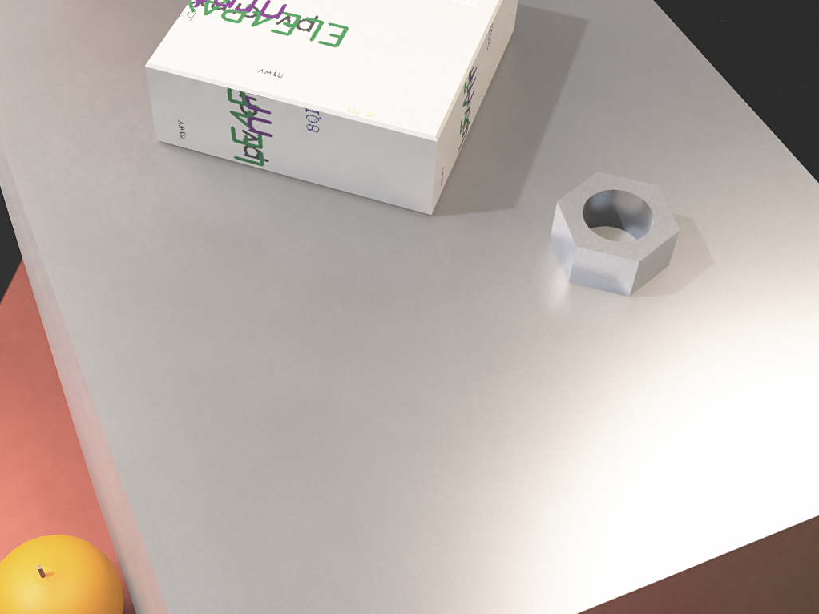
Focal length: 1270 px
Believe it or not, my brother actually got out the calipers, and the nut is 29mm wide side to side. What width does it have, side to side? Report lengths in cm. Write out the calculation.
Real size = 2.9 cm, as given
Answer: 2.9 cm
